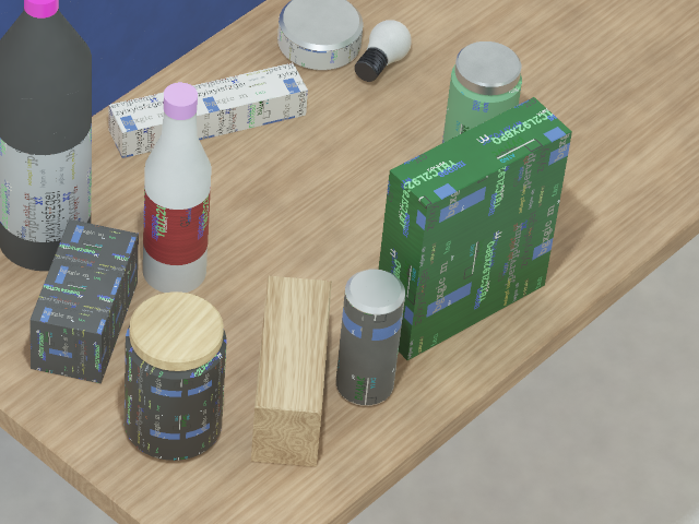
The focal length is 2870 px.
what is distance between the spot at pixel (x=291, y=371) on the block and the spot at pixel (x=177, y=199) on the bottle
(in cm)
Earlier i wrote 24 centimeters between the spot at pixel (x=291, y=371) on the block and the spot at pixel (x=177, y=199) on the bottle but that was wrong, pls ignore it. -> It's about 19 centimeters.
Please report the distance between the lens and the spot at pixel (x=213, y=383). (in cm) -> I'd estimate 248 centimeters.
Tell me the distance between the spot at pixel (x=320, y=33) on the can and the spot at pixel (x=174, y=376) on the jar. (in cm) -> Around 55 centimeters, point to point.
